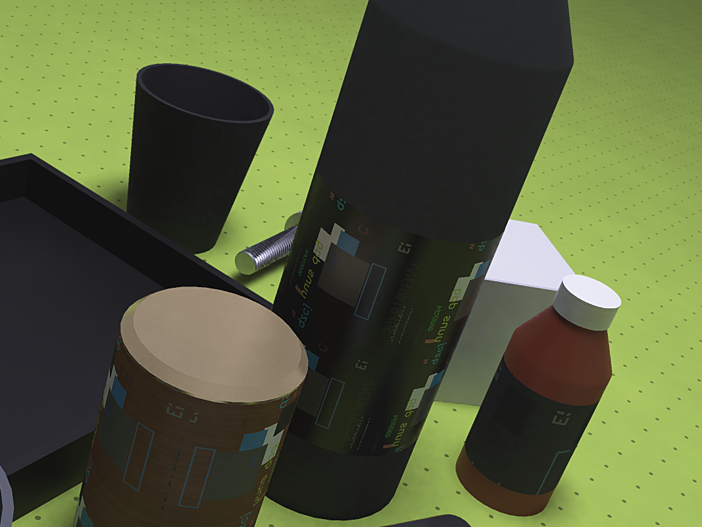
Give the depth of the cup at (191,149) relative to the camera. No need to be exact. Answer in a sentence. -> Measured from the camera, the cup at (191,149) is 63 cm away.
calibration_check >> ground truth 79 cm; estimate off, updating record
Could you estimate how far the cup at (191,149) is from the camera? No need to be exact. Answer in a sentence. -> In camera coordinates, the cup at (191,149) has a depth of 79 cm.
